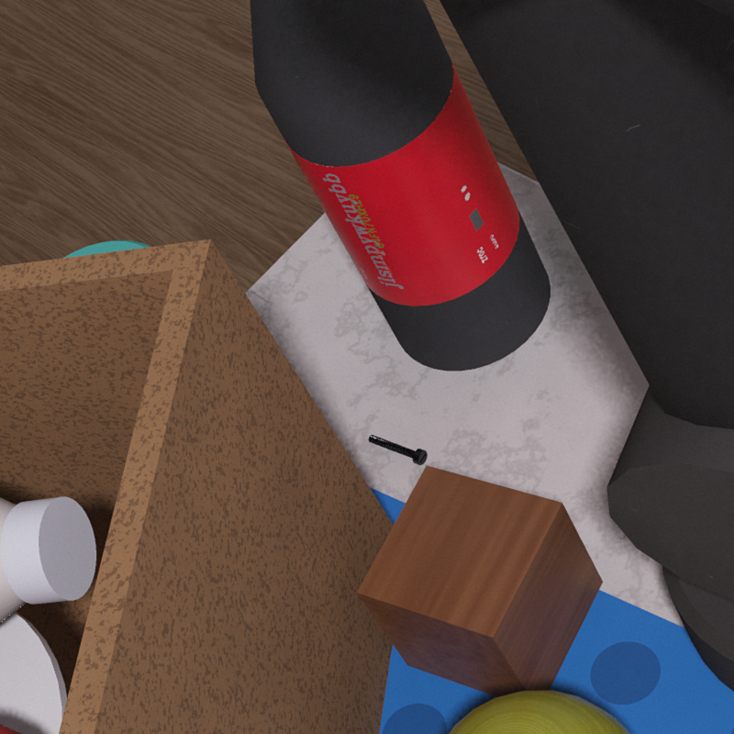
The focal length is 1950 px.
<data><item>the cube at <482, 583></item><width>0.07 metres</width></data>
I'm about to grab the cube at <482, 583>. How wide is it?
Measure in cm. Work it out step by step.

Physical size ≈ 7.0 cm (given)
No estimate is needed, so the answer is 7.0 cm.
